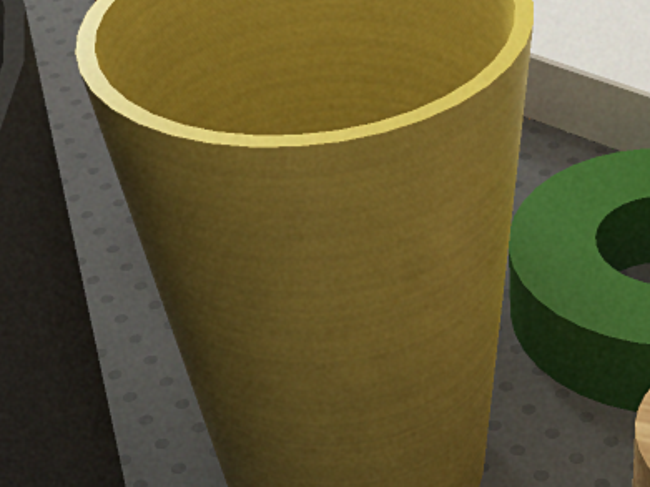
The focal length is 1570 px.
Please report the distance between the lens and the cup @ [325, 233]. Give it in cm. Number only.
23.8
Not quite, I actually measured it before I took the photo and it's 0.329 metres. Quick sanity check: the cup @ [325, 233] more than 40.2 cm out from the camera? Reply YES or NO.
NO
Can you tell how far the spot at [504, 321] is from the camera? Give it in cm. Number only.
48.1
